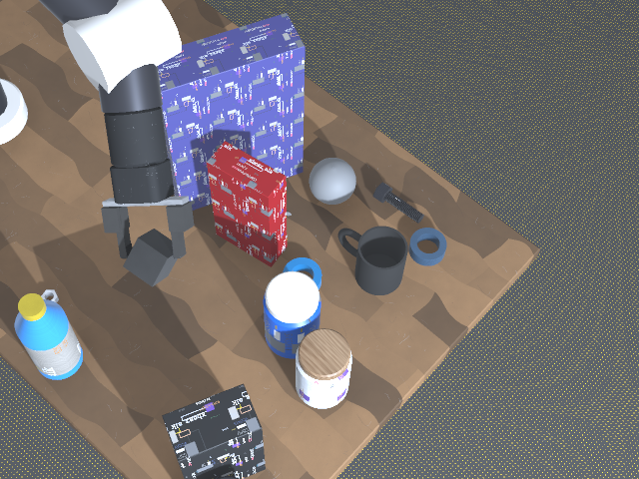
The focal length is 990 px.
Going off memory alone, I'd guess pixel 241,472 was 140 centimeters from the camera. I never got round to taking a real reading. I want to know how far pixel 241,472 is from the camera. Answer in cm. 120.3
